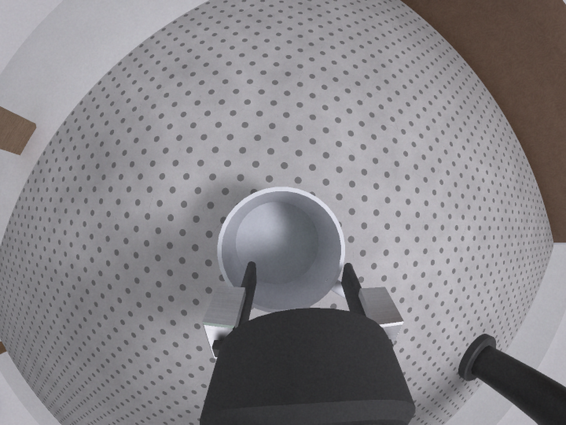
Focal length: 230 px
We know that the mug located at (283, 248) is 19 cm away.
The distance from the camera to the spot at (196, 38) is 20 cm.
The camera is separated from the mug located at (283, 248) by 19 cm.
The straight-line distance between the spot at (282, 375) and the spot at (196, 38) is 31 cm.
